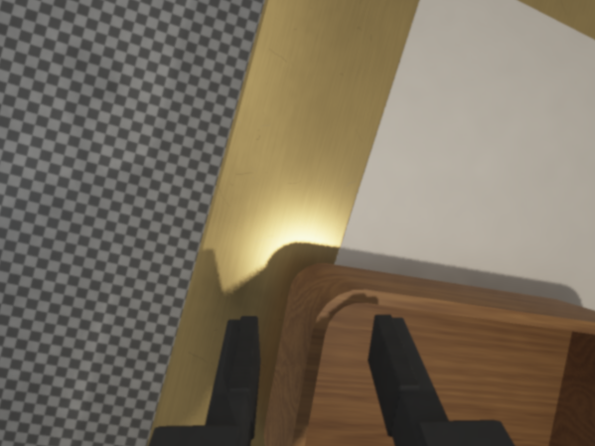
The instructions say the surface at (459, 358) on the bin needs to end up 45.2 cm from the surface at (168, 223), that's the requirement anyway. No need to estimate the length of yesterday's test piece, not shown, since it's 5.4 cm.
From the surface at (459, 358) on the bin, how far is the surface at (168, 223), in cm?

75.5 cm

